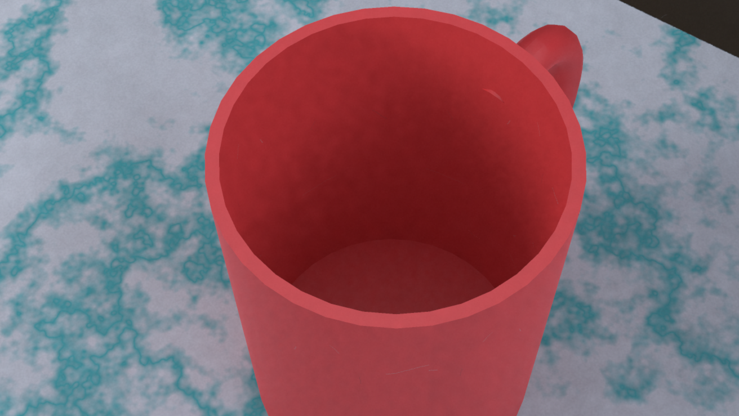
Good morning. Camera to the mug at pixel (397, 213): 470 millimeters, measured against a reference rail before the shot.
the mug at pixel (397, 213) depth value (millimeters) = 470
